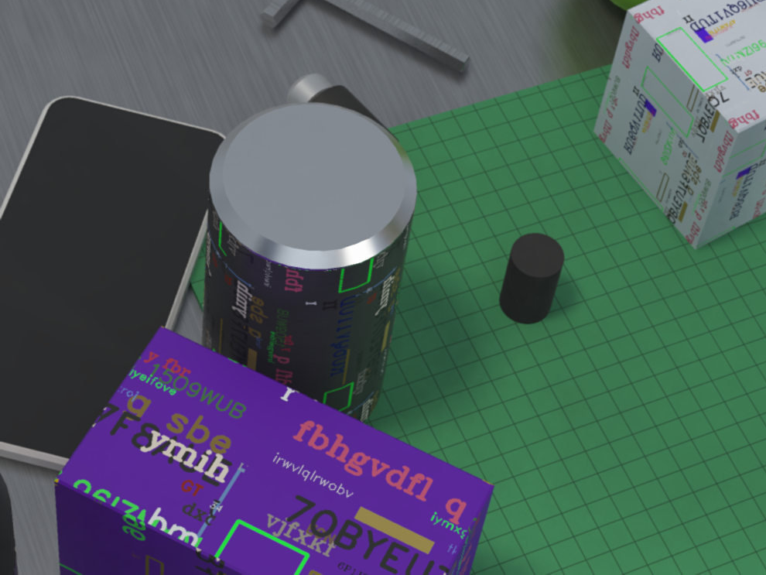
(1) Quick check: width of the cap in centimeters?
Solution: Around 1.9 cm.
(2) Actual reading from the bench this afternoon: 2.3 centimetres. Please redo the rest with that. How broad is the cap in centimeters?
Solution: 2.3 cm.
